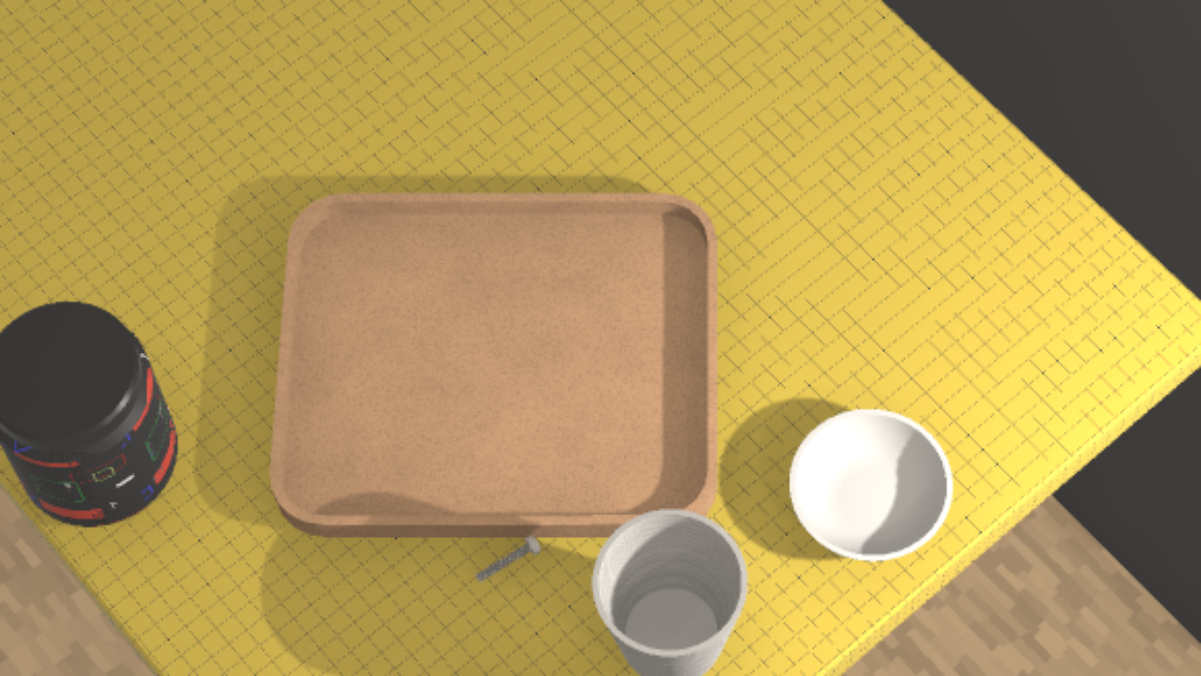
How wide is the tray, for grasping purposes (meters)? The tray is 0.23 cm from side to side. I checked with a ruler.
That 0.23 cm doesn't fit this picture. I'd estimate 0.23 metres.
